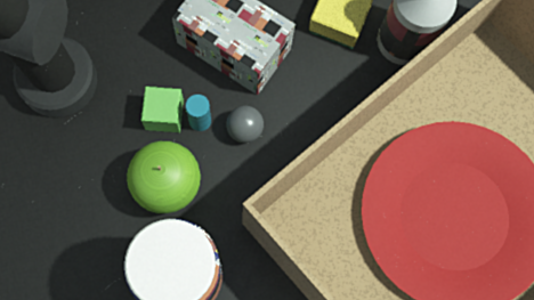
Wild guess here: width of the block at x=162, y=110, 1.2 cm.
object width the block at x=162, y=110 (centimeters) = 4.5
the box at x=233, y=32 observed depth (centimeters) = 77.3
